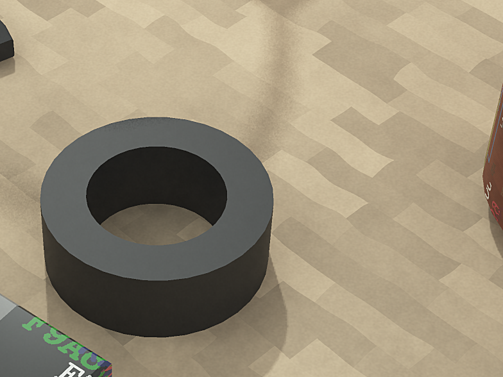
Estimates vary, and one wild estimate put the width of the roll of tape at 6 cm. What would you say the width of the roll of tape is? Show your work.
Depth ≈ 31.0 cm
Endpoints: (42, 226), (271, 226)
Size in pixels = 271 − 42 = 229 px
Focal length ≈ 1400 px
Physical size = depth × size in pixels ÷ focal length = 31.0 × 229 ÷ 1400 = 5.1 cm
